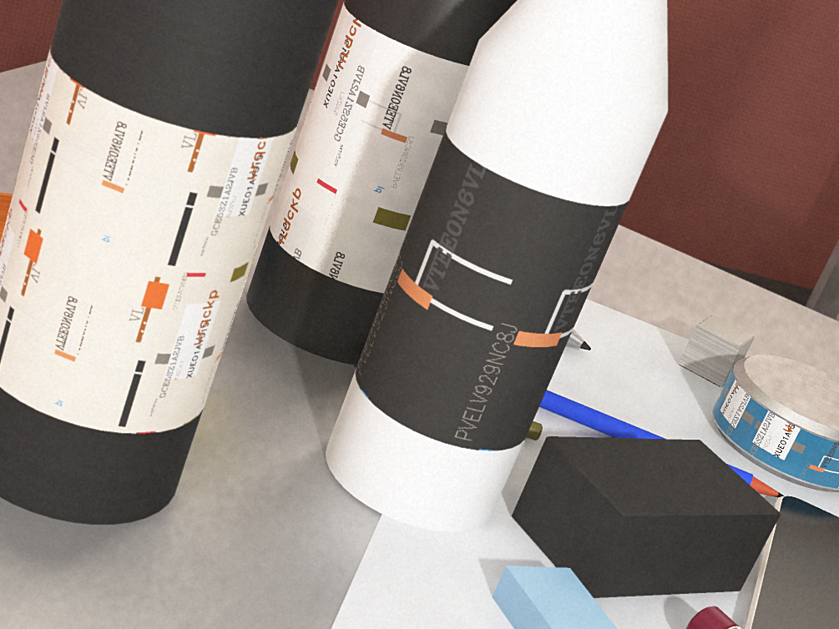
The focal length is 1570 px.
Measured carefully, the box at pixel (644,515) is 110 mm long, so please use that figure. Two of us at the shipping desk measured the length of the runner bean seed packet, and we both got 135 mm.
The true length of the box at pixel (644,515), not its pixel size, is 110 mm.
